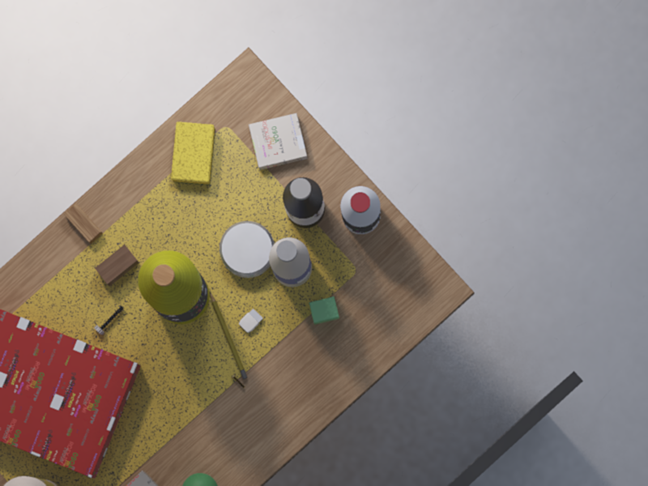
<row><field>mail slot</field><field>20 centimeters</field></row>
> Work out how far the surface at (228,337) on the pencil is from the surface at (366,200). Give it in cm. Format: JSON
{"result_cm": 32}
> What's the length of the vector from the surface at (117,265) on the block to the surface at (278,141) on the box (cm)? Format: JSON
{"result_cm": 31}
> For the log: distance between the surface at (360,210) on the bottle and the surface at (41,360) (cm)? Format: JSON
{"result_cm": 54}
